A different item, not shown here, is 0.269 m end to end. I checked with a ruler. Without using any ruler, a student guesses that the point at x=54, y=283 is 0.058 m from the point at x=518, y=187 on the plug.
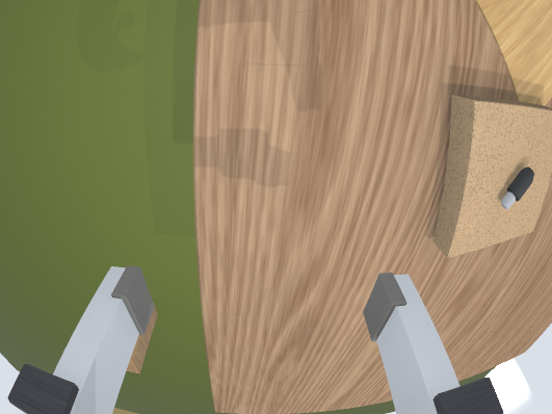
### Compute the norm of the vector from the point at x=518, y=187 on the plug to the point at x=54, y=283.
2.294 m

